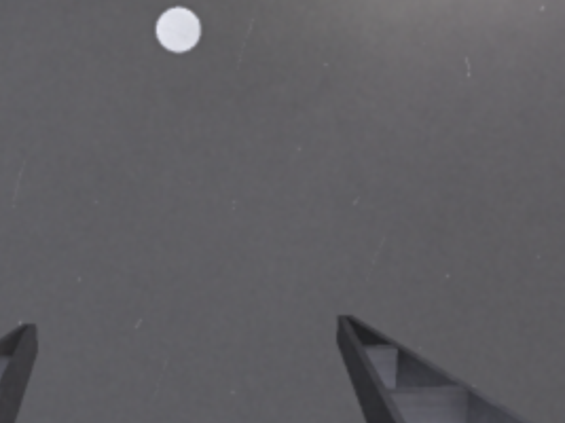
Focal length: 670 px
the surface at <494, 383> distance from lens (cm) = 46.2
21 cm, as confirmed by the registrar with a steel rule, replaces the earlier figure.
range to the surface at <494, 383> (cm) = 21
